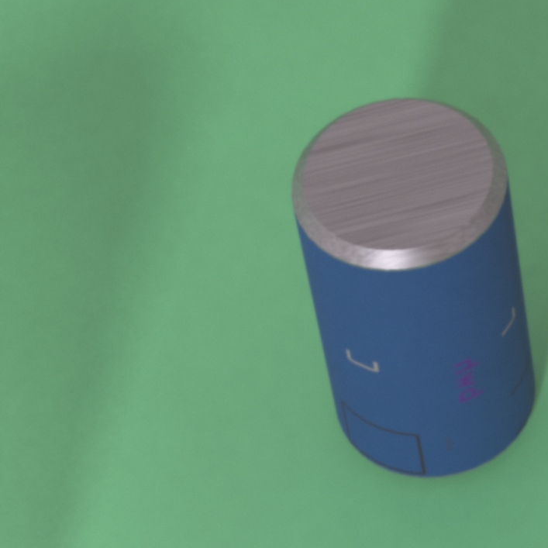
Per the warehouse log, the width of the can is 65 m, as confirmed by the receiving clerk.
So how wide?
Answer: It looks closer to 65 mm, so I'd double-check that 65 m.
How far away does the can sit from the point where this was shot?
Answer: It's roughly 1107 mm from the lens.
